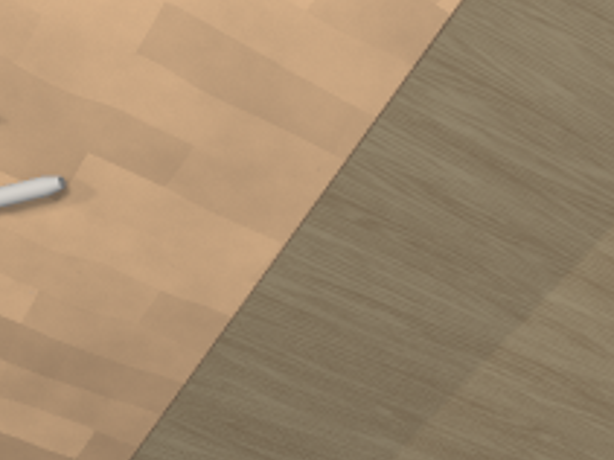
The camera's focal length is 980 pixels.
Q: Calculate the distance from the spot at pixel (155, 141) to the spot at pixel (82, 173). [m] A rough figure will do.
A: 0.04 meters
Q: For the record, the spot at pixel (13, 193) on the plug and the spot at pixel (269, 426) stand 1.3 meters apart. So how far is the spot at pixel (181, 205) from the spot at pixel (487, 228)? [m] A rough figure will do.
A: 1 meter
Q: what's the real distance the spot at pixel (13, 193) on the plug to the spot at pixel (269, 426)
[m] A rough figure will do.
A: 1.3 meters
